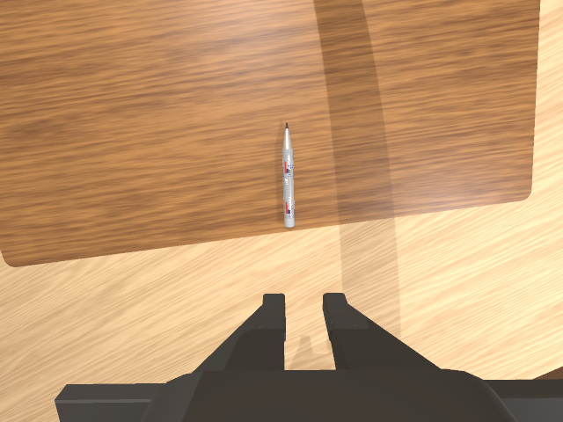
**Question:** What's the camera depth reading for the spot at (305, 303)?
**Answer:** 453 mm

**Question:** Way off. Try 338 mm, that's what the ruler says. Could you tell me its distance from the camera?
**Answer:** 338 mm

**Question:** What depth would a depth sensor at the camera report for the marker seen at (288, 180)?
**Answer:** 298 mm

